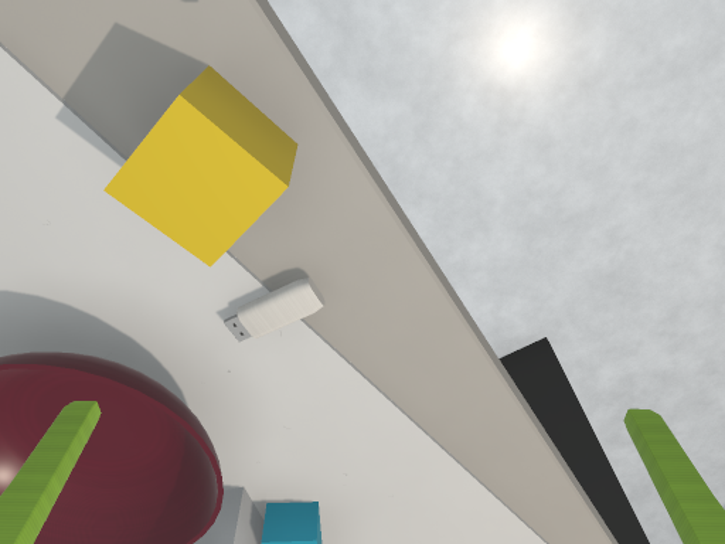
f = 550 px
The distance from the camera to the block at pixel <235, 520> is 329 millimeters.
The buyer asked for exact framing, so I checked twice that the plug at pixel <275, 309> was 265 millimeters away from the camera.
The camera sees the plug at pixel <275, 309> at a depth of 265 millimeters.
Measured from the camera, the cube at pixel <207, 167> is 191 millimeters away.
